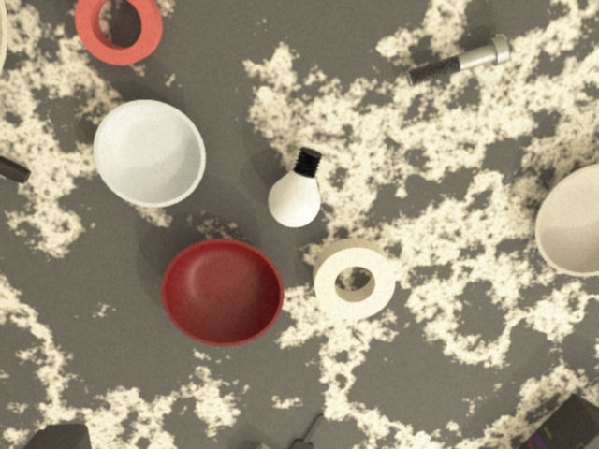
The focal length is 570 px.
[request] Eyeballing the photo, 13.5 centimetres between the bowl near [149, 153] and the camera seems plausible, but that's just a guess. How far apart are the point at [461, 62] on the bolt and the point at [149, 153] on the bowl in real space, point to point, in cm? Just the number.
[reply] 22.6
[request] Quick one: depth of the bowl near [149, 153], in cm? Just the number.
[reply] 40.6
